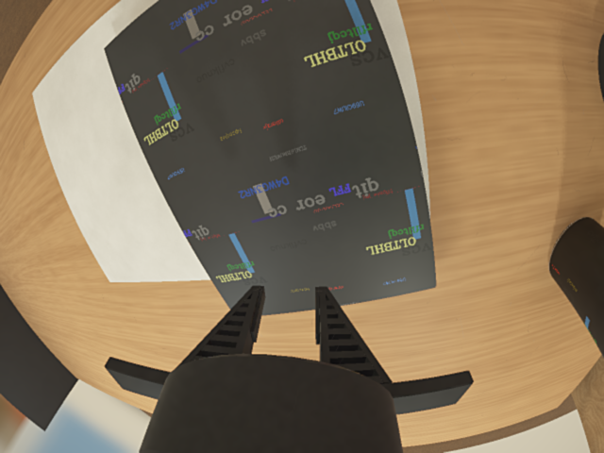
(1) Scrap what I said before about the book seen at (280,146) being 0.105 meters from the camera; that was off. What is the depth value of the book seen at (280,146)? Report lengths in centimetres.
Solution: 13.9 centimeters
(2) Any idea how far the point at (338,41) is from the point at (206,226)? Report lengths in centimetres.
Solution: 13.8 centimeters
